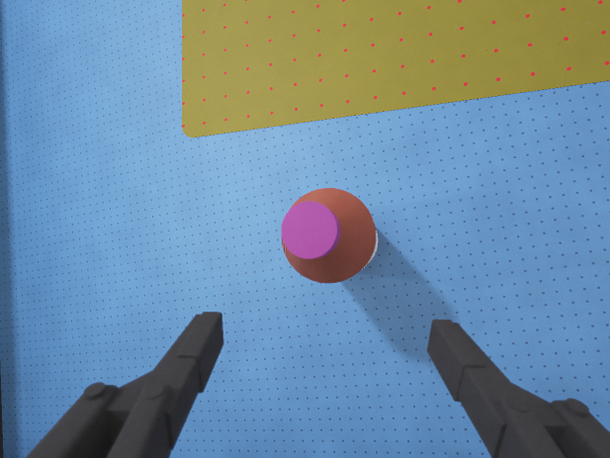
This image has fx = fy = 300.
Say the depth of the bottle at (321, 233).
15.6 centimetres.

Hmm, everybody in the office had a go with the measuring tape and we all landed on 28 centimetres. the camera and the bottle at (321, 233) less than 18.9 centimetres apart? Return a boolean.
False

